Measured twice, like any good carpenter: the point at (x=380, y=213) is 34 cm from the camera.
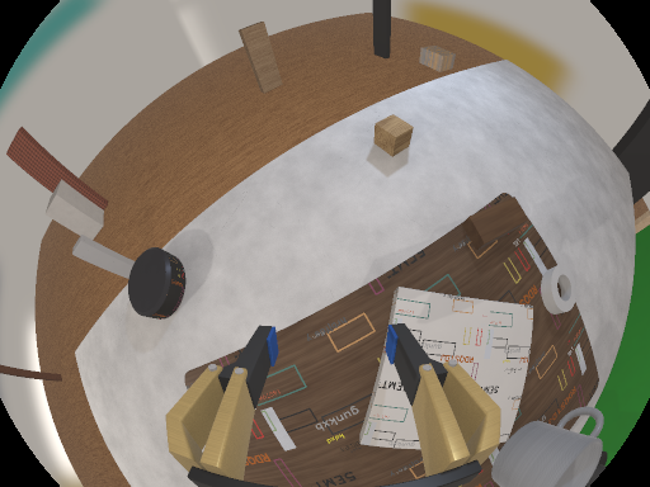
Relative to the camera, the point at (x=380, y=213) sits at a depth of 34 cm.
